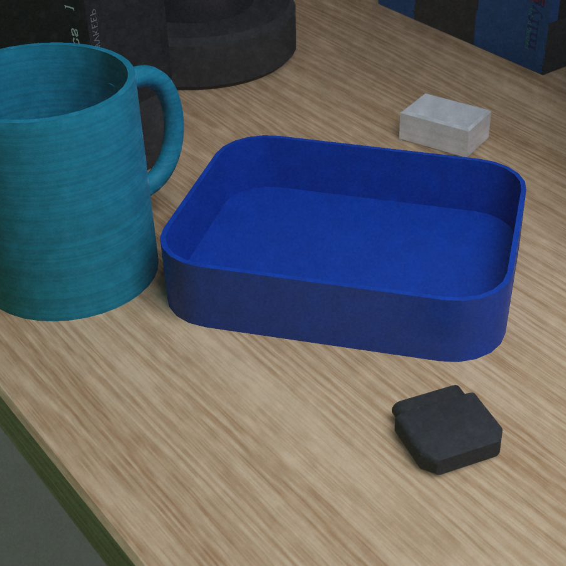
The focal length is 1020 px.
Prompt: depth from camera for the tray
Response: Somewhere near 50.6 centimetres.

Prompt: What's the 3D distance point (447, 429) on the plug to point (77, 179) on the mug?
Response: approx 18.2 centimetres

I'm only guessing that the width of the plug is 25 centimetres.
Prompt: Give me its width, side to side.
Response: I'd say 3.7 centimetres.

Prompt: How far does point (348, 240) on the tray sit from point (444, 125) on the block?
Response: Looks like 11.3 centimetres.

